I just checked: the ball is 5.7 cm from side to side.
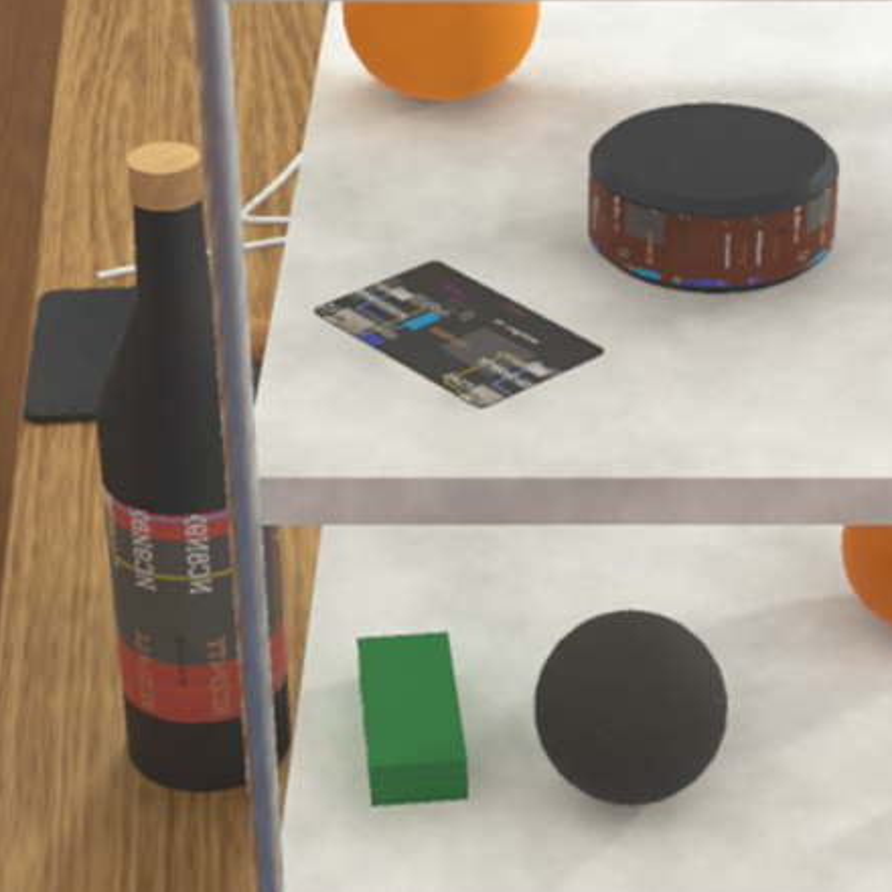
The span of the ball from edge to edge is 5.7 cm.
